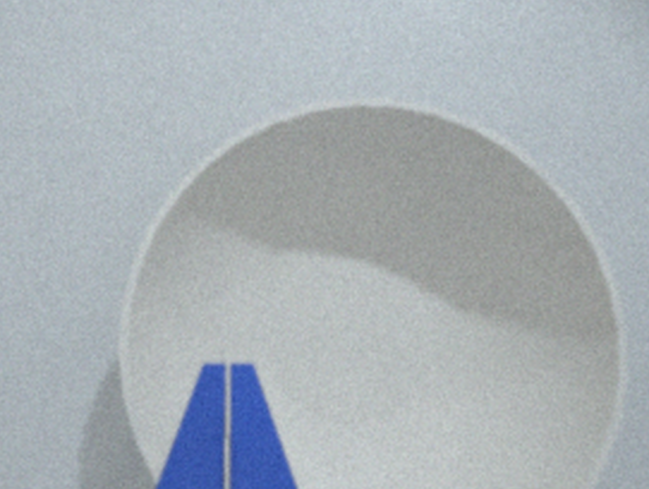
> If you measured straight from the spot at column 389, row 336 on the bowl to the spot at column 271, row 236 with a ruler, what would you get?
About 6.7 cm.
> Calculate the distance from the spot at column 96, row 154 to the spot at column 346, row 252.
About 12.2 cm.
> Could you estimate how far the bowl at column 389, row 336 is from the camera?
About 28.4 cm.
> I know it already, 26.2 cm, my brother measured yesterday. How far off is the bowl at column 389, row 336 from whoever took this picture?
26.2 cm.
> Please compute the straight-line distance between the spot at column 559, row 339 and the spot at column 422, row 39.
About 13.4 cm.
